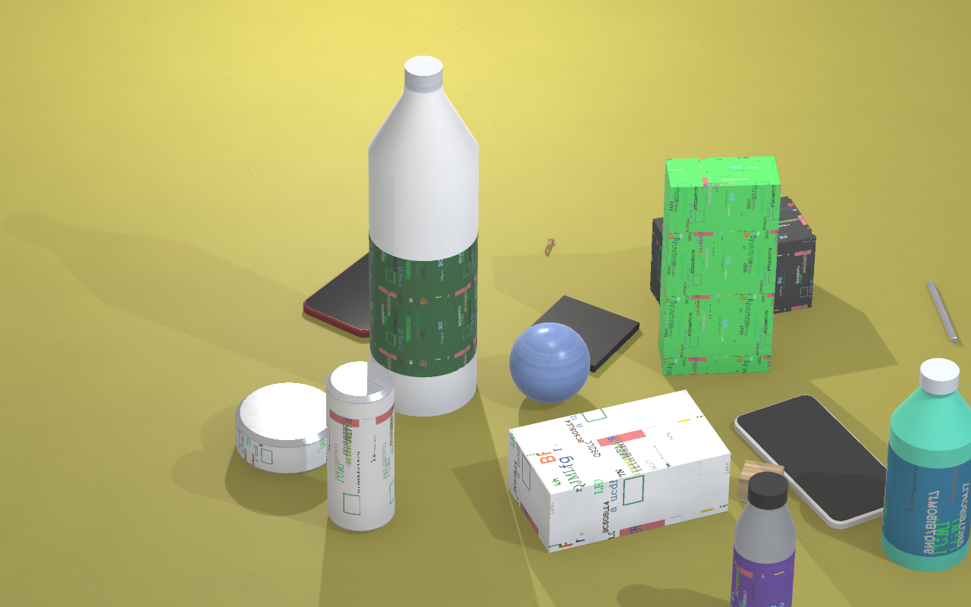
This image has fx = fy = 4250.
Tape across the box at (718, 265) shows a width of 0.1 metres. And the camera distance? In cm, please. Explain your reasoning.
Real size = 10.0 cm (your figure)
Endpoints: (662, 263), (775, 268)
Size in the image = √((775 - 662)² + (268 - 263)²) = 113 px
Distance from the camera = focal length · real size / size in the image = 4250 · 10.0 / 113 = 376.1 cm
